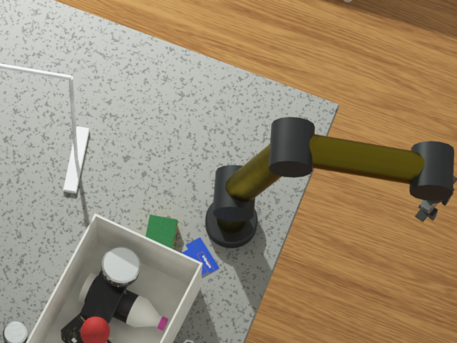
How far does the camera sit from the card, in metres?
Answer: 4.73m
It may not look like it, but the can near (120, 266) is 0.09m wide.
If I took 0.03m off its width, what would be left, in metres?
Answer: 0.06m
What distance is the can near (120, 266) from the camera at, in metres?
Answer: 4.85m
